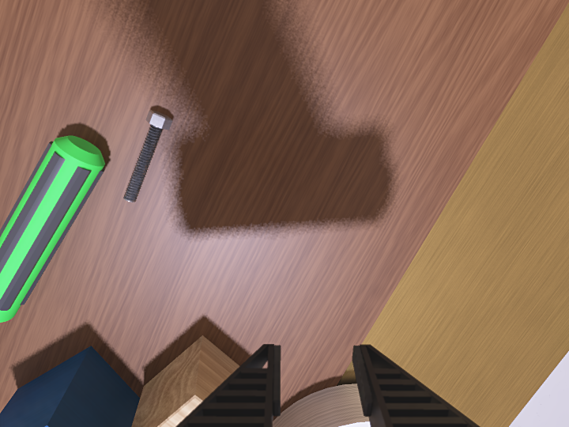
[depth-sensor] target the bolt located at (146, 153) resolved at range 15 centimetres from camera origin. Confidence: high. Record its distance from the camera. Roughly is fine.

15 centimetres

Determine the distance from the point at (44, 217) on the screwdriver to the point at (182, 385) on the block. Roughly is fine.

8 centimetres

